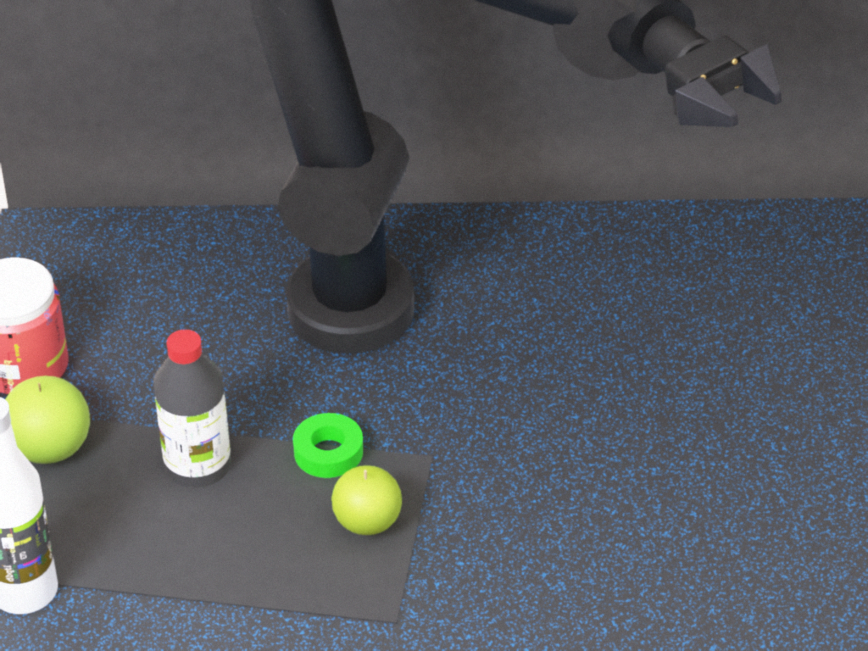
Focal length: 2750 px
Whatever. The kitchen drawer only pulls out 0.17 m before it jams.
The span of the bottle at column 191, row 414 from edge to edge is 0.06 m.
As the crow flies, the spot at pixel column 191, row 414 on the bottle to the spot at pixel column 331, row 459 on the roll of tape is 0.15 m.
